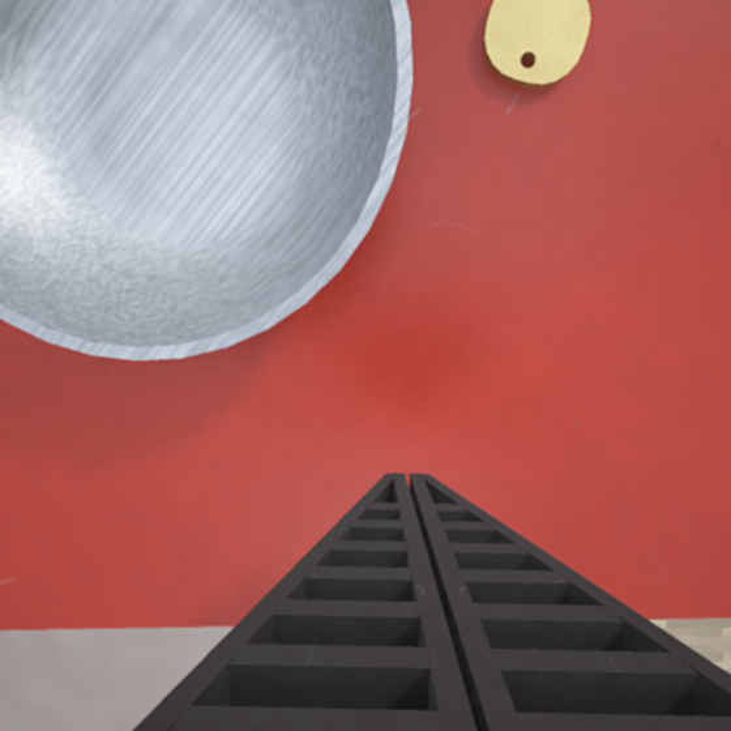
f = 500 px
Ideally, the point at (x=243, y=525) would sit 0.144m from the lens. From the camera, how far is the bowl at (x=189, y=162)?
Roughly 0.133m
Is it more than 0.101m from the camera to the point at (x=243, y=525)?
Yes
